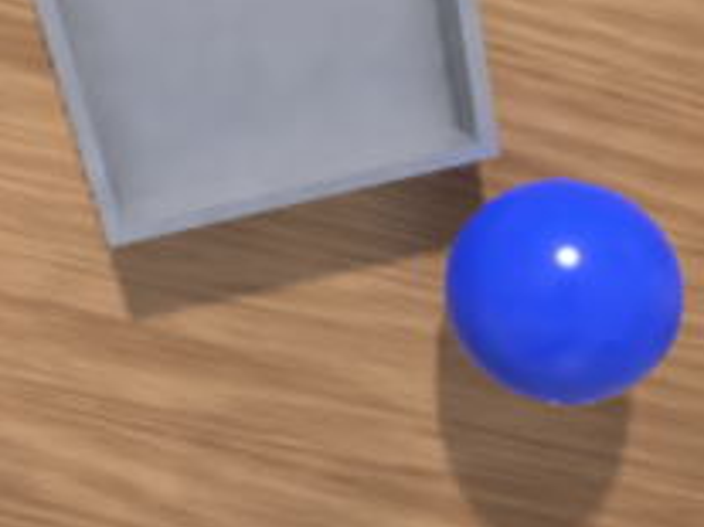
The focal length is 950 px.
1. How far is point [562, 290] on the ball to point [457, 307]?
Around 1.1 inches, point to point.
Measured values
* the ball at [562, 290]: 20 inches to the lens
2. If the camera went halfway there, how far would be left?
Going by the figure you gave, it's 10 inches.
